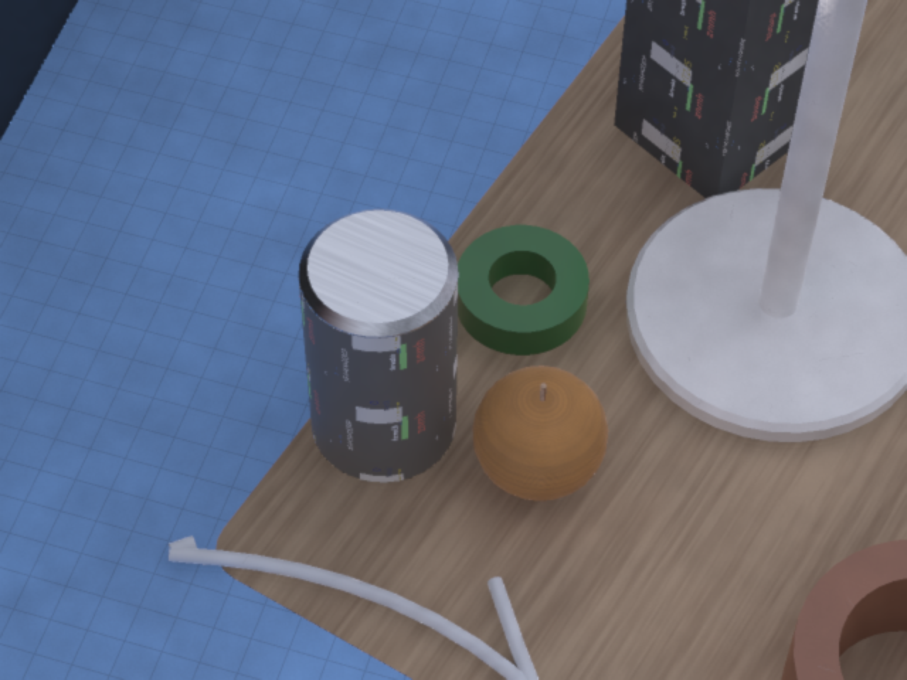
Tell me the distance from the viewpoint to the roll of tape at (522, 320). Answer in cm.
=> ~101.9 cm
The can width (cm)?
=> ~6.4 cm
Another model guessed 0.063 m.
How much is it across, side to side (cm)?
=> ~6.4 cm
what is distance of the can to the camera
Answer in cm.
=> ~89.6 cm
